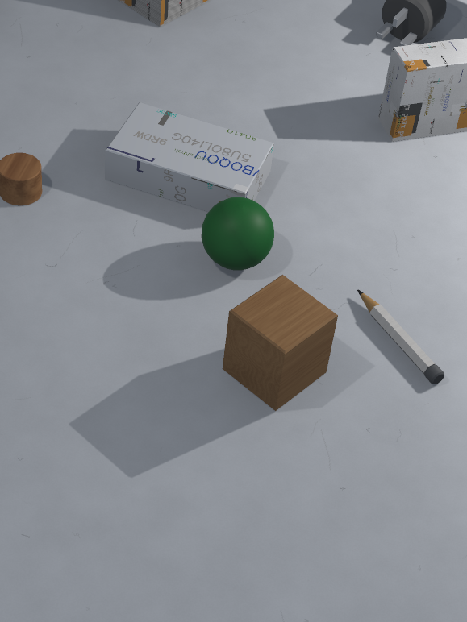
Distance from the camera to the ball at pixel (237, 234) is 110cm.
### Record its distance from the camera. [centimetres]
110cm.

